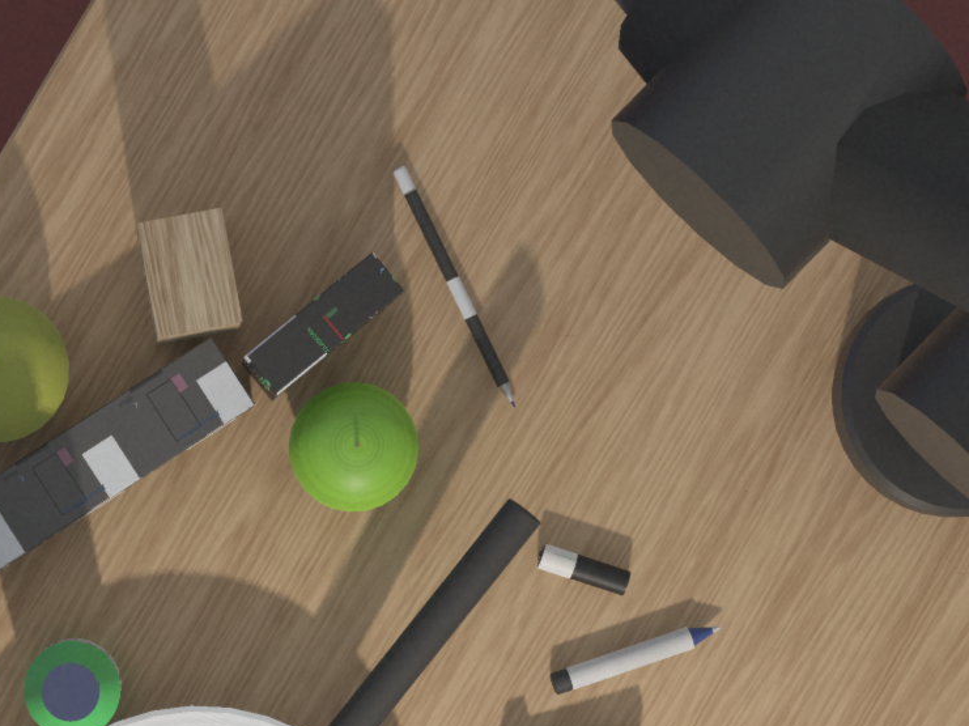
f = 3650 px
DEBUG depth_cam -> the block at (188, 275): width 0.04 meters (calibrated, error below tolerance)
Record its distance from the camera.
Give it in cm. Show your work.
True size: about 4.0 cm (your figure)
Edge pixels: (147, 283), (231, 268)
Size in the image = sqrt((231 - 147)^2 + (283 - 268)^2) = 85 px
Distance from the camera = focal length * true size / size in the image = 3650 * 4.0 / 85 = 171.8 cm
